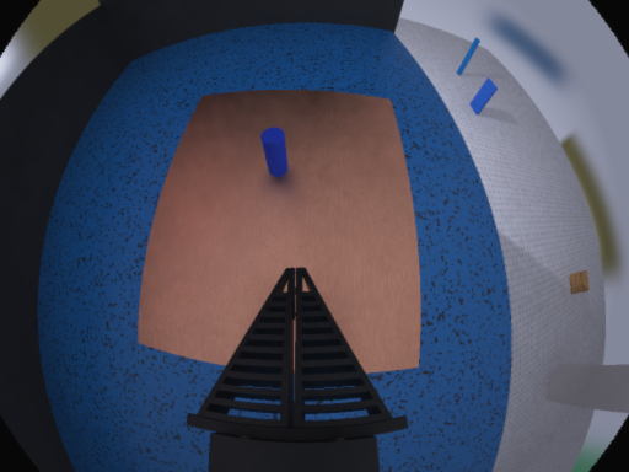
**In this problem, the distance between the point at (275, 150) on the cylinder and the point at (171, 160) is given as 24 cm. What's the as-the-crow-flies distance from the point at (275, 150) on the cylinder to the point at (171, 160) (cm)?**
24 centimetres

